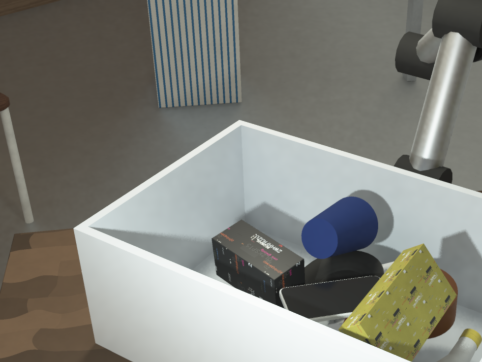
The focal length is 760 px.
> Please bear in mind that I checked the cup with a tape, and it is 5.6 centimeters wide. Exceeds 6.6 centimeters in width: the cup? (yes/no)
No
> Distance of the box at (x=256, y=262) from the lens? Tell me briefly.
The camera sees the box at (x=256, y=262) at a depth of 81.1 centimeters.
